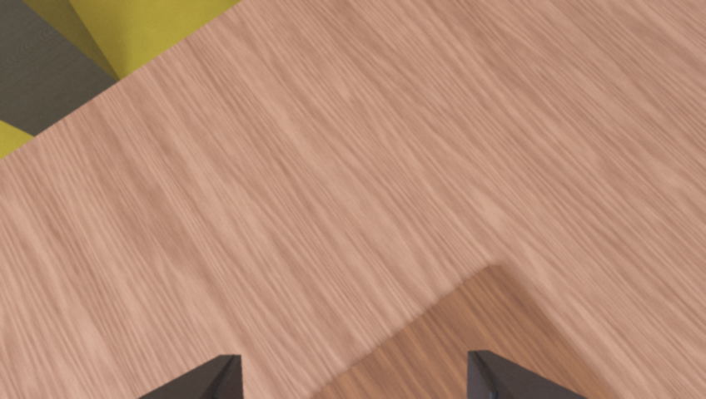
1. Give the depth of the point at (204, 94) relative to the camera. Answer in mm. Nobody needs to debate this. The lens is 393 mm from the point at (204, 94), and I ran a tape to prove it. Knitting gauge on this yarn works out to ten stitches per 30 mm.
393 mm
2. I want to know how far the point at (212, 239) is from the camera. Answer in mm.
356 mm
